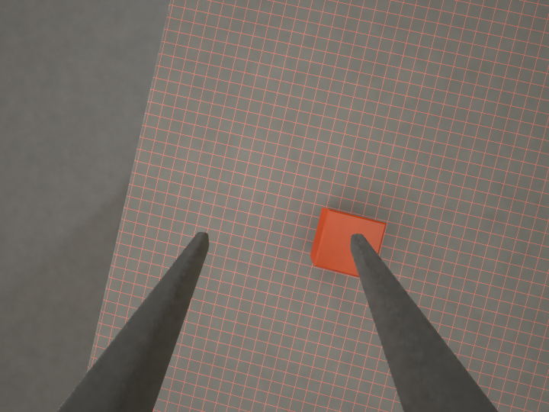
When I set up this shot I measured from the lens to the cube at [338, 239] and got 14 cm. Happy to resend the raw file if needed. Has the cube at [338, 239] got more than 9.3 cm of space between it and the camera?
Yep

